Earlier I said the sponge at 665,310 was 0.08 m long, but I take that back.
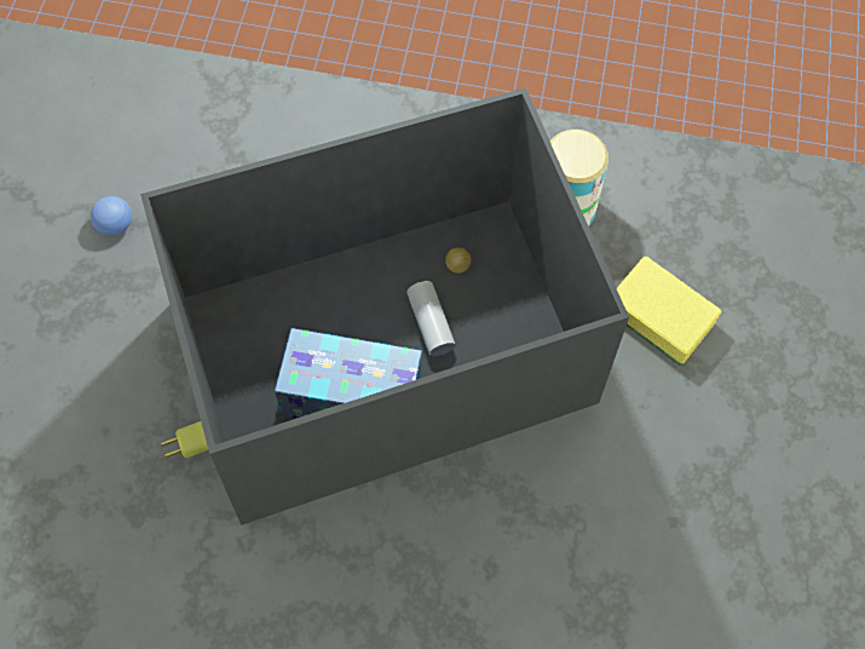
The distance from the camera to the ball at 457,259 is 1.37 m.
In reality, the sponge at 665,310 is 0.07 m wide.
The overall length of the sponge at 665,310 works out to 0.1 m.
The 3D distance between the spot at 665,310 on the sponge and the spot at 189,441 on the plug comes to 0.5 m.
